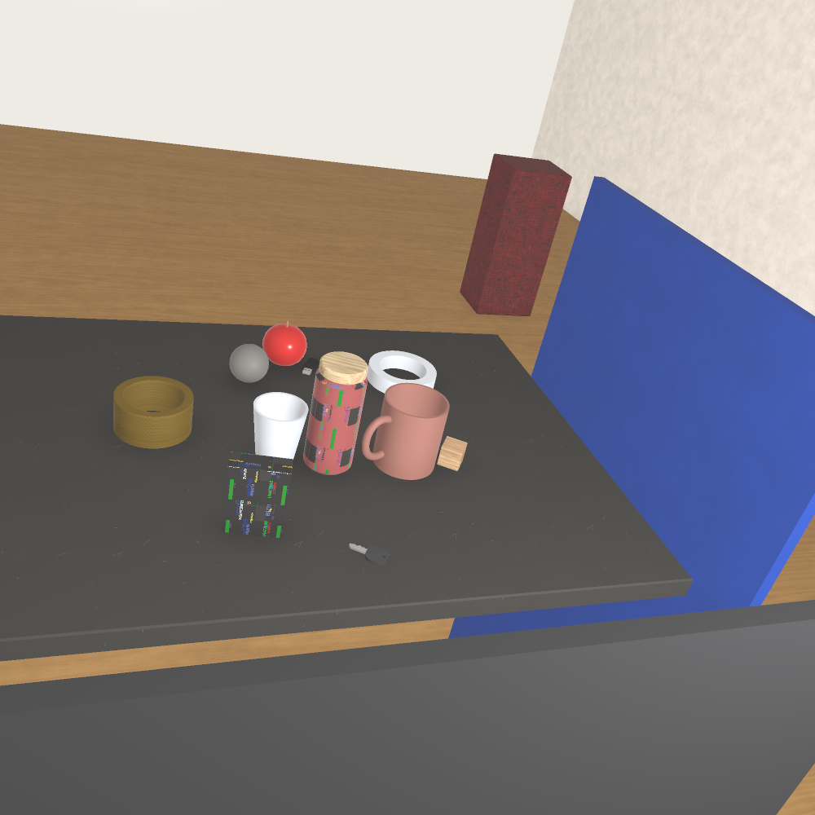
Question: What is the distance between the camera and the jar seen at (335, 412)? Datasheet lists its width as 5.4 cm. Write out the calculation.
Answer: Physical size ≈ 5.4 cm (from the question)
Endpoints: (310, 409), (360, 417)
Apparent size = √((360 − 310)² + (417 − 409)²) = 51 px
Focal length ≈ 800 px
Depth = focal length × physical size ÷ apparent size = 800 × 5.4 ÷ 51 = 84.7 cm
